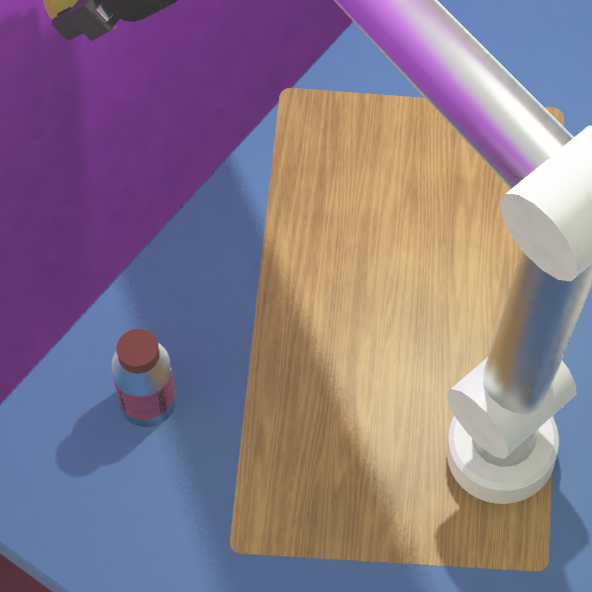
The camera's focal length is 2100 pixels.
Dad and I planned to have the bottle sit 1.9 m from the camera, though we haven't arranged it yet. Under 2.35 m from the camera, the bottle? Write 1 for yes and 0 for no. 1
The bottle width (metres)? 0.04 m
